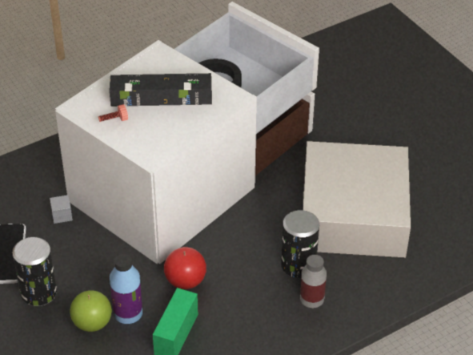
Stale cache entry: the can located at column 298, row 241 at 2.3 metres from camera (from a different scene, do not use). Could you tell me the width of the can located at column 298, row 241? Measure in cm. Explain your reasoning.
Depth ≈ 210.7 cm
Endpoints: (282, 243), (317, 244)
Apparent size = √((317 − 282)² + (244 − 243)²) = 35 px
Focal length ≈ 1160 px
Actual size = depth × apparent size / focal length = 210.7 × 35 / 1160 = 6.4 cm
